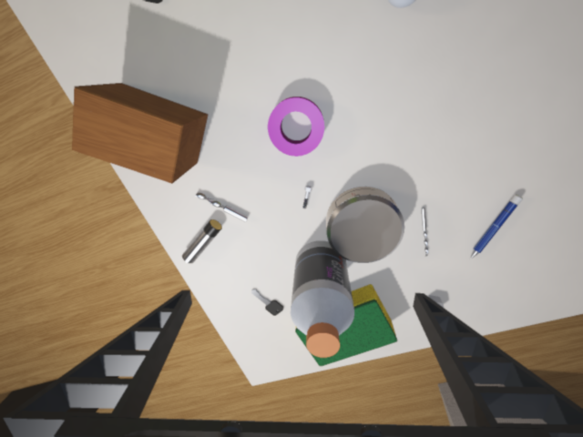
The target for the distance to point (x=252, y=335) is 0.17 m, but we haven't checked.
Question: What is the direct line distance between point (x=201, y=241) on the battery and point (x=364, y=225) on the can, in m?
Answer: ~0.194 m

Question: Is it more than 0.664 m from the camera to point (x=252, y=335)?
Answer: No

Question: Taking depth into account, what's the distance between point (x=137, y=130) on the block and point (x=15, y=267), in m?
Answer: ~1.366 m

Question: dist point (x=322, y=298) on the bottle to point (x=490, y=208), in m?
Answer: ~0.224 m

